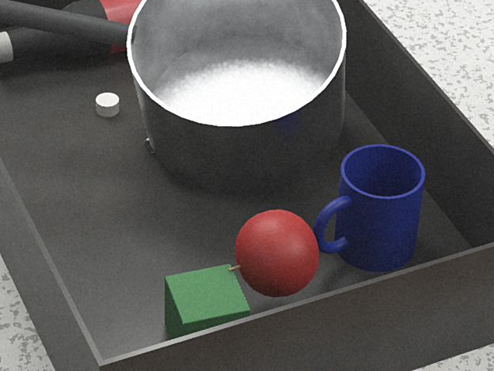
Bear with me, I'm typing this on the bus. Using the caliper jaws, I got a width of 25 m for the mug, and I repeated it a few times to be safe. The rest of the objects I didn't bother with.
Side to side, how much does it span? 25 m can't be right. It looks like about 0.08 m.
